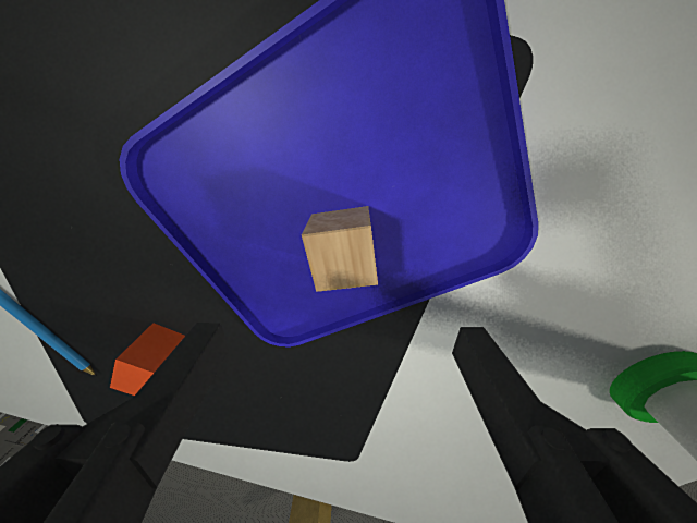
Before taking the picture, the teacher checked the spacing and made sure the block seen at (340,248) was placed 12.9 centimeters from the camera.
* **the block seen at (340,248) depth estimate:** 12.9 centimeters
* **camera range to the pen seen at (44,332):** 21.1 centimeters
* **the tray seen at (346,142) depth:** 13.7 centimeters
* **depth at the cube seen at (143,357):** 18.6 centimeters
